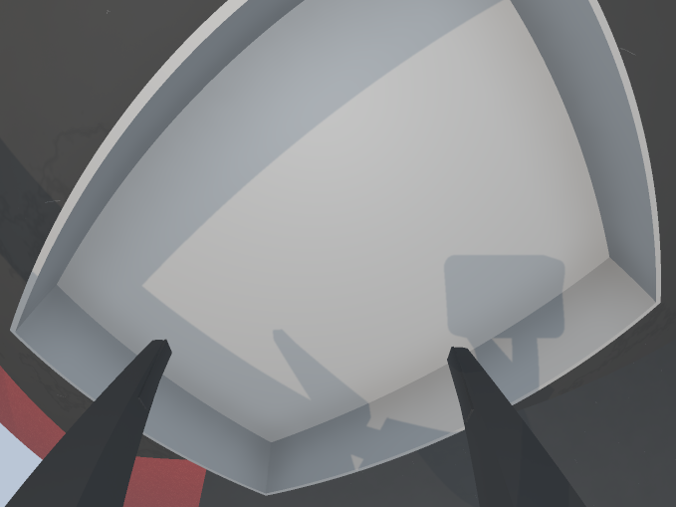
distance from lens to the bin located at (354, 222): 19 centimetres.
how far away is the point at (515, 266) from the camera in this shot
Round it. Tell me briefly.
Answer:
Depth: 21 centimetres.
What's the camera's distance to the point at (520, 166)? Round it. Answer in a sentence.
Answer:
The camera is 17 centimetres from the point at (520, 166).
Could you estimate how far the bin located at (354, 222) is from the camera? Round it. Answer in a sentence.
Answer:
The depth is 19 centimetres.
